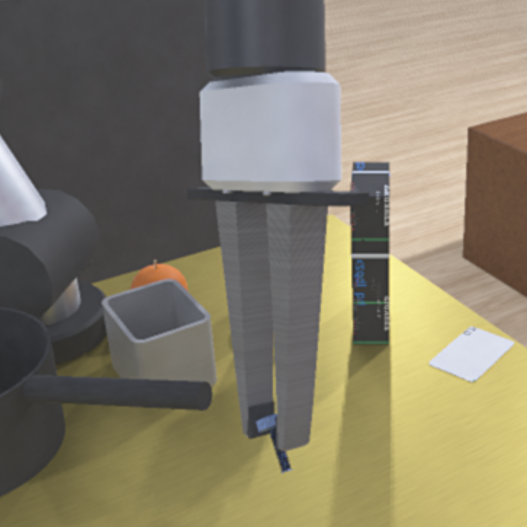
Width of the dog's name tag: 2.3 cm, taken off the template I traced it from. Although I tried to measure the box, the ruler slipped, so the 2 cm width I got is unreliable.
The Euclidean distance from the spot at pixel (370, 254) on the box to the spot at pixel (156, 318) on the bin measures 24 cm.
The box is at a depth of 89 cm.
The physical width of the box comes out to 4 cm.
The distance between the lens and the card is 92 cm.
